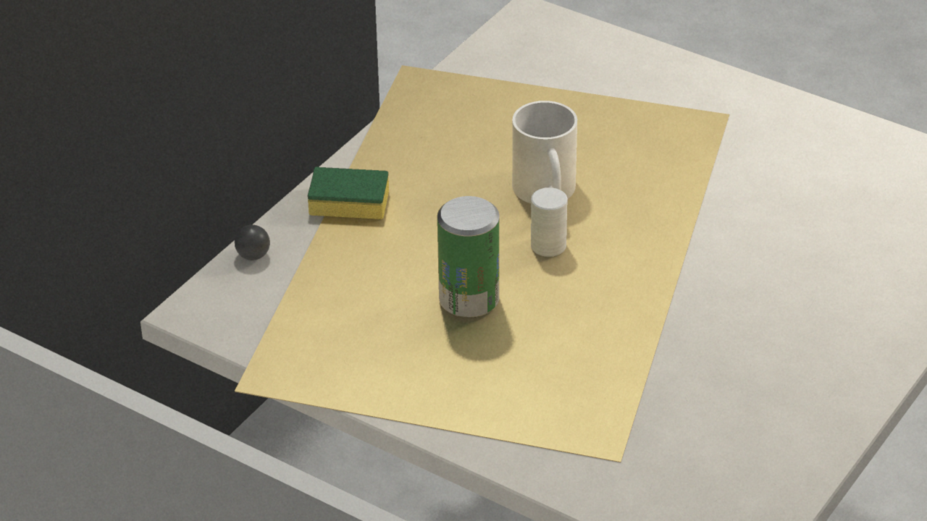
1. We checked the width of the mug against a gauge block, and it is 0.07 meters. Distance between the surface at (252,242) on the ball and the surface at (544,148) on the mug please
About 0.33 meters.
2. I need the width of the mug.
0.07 meters.
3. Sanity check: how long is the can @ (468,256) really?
About 0.13 meters.
